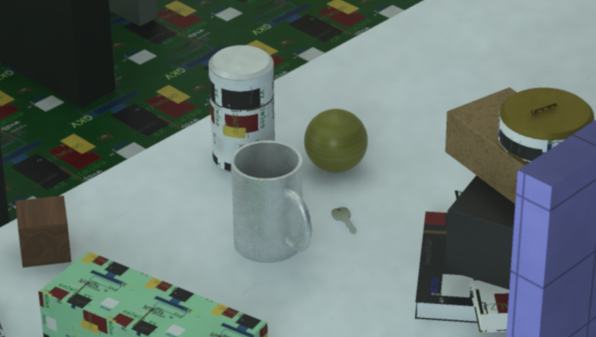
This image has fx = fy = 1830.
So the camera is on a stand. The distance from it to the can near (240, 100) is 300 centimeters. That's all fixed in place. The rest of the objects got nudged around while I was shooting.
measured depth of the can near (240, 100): 300 centimeters
